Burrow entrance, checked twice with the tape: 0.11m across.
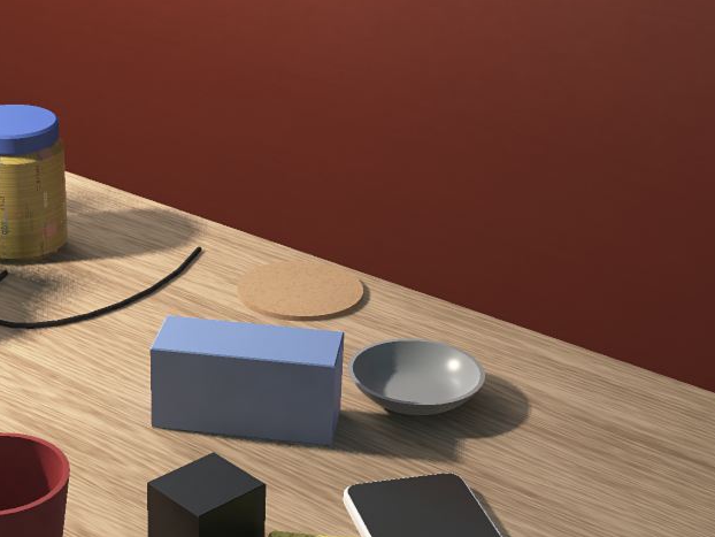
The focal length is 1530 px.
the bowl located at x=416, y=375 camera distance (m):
0.97
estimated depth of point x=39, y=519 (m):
0.69
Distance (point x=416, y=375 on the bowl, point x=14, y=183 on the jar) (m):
0.32
